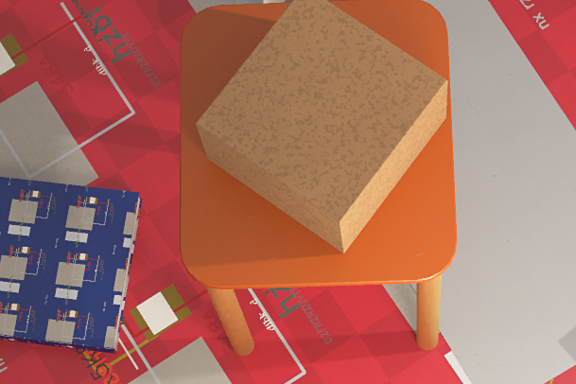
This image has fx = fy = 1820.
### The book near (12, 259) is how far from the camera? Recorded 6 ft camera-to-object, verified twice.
6 ft

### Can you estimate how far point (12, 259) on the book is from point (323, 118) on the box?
1.7 ft

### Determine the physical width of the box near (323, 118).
0.5 ft

